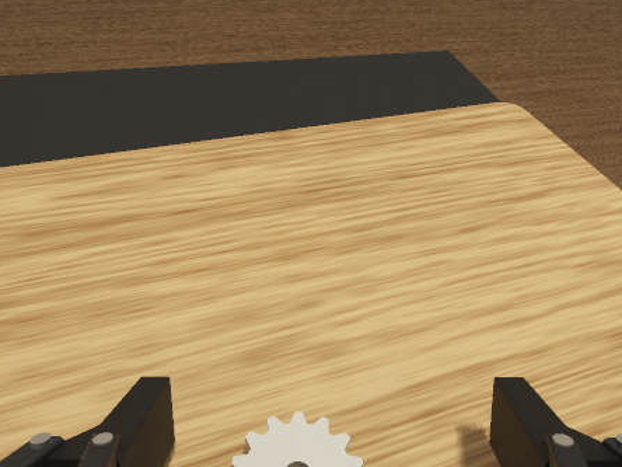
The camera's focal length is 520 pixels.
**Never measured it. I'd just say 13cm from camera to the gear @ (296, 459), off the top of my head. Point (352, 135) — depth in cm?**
about 31.2cm

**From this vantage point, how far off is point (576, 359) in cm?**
about 20.3cm

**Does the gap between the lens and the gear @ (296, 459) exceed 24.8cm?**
no

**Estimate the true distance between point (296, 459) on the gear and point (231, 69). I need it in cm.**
about 28.1cm

